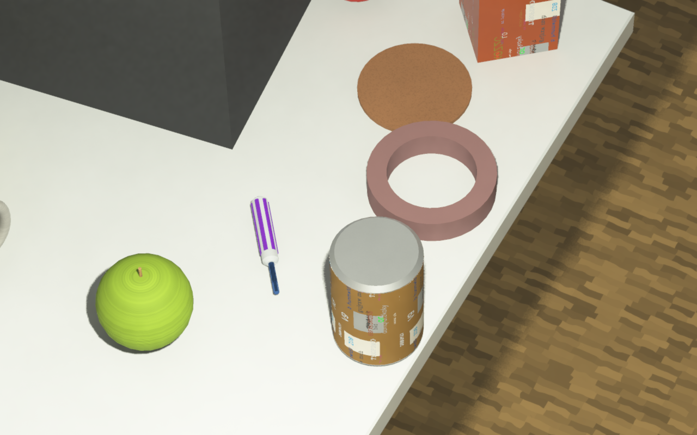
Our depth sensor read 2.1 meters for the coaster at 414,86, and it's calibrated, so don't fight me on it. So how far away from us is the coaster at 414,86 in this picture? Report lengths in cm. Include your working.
Depth = 210.0 cm (from the question)
Answer: 210.0 cm
